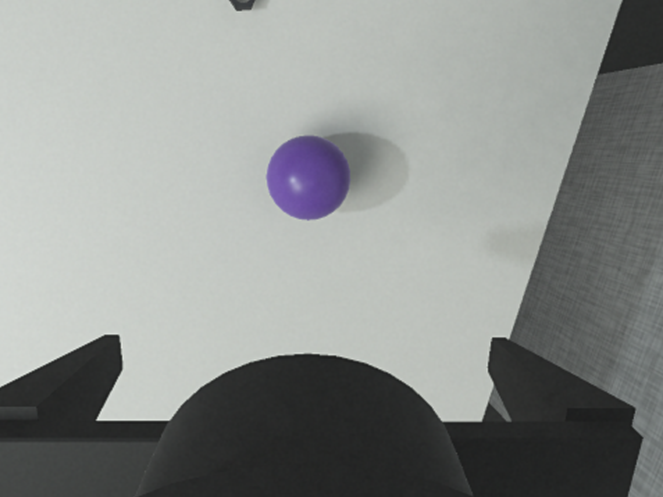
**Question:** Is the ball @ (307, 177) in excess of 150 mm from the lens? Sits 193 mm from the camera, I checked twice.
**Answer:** yes

